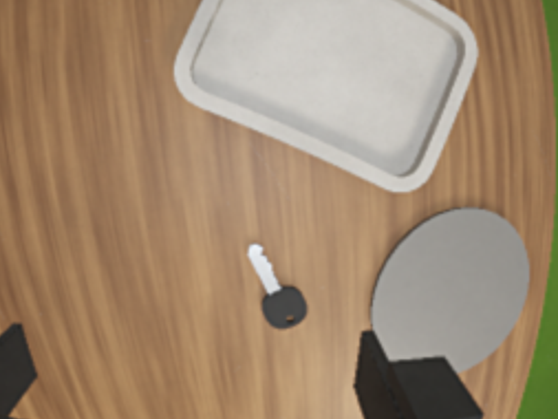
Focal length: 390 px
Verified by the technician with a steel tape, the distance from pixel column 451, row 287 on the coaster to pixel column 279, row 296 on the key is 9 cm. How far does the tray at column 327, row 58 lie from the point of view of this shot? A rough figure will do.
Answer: 16 cm.
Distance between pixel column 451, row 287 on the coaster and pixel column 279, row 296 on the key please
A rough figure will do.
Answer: 9 cm.
